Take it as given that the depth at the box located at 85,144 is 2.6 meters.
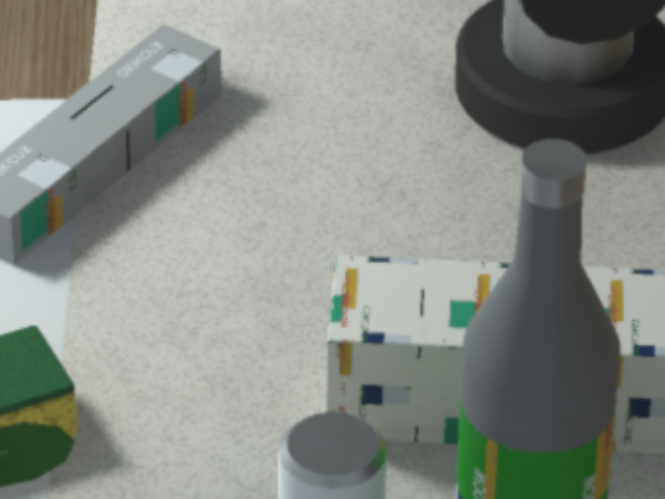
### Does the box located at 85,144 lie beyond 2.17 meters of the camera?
yes

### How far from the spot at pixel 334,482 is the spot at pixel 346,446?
0.03 meters

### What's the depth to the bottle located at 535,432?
2.13 meters

